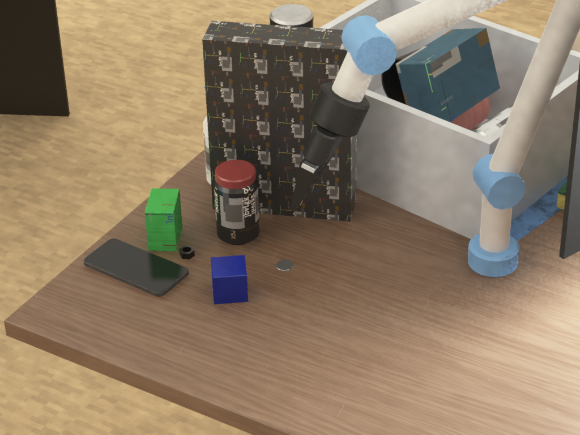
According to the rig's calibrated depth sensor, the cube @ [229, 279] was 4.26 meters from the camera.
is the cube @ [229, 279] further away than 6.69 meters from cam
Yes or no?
no
